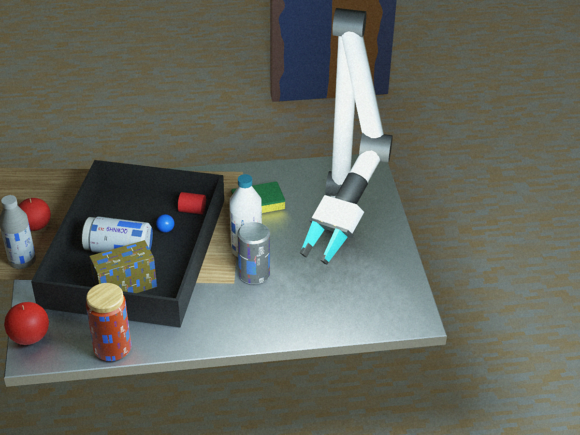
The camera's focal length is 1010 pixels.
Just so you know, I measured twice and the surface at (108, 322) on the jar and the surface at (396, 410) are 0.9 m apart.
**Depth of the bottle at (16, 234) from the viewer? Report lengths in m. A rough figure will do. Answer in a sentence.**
The camera depth at the bottle at (16, 234) is 1.8 m.

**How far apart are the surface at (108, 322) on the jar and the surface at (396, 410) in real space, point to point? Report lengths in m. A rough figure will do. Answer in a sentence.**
From the surface at (108, 322) on the jar to the surface at (396, 410) it is 0.9 m.

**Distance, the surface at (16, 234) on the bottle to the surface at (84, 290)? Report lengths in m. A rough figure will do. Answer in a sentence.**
As the crow flies, the surface at (16, 234) on the bottle to the surface at (84, 290) is 0.2 m.

